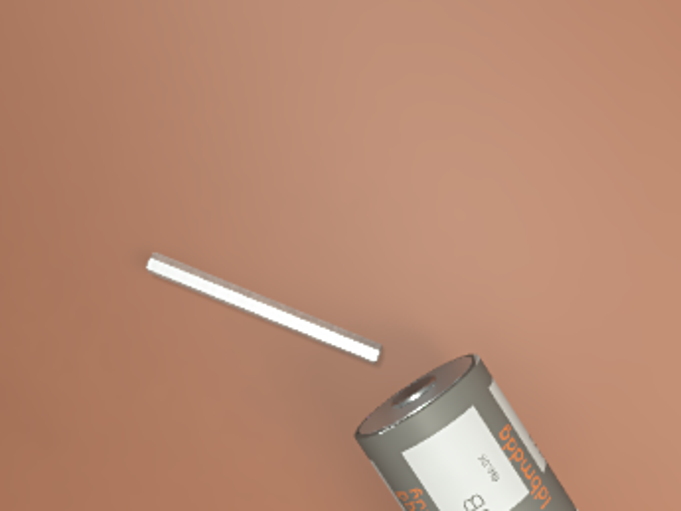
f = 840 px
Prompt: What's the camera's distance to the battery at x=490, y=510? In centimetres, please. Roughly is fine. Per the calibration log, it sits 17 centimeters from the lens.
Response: 17

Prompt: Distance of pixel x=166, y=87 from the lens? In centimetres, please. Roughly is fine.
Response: 20

